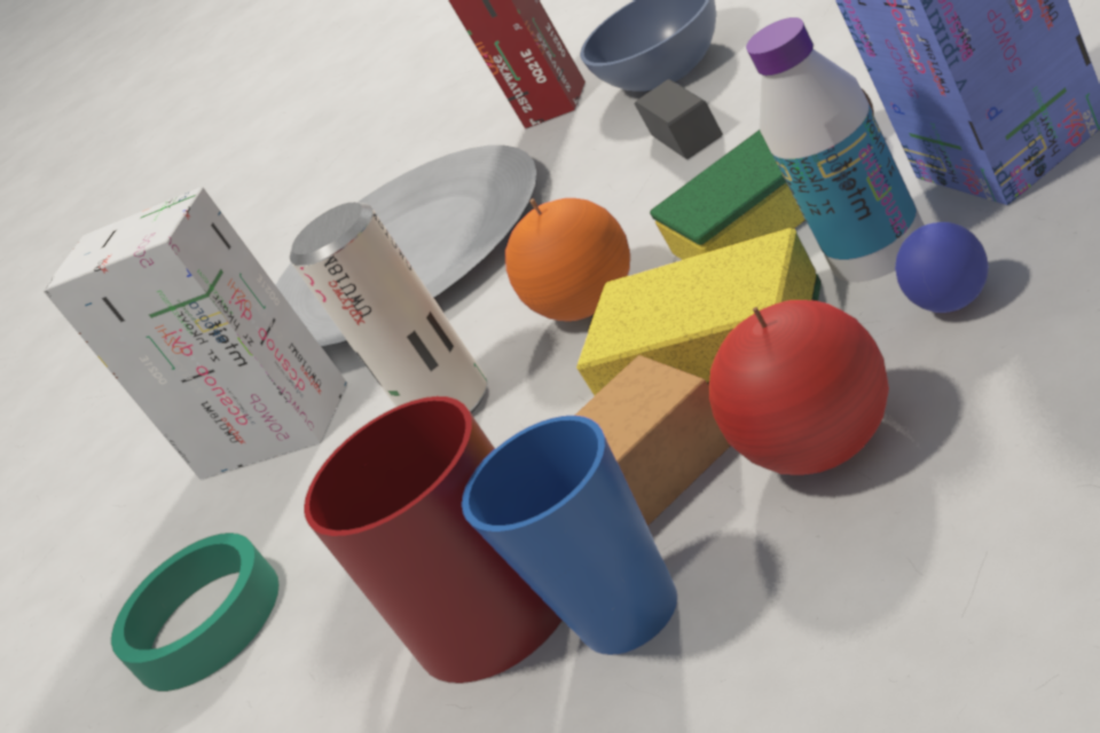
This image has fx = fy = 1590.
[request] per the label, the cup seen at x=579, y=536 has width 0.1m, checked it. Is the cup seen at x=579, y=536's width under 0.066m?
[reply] Nope.
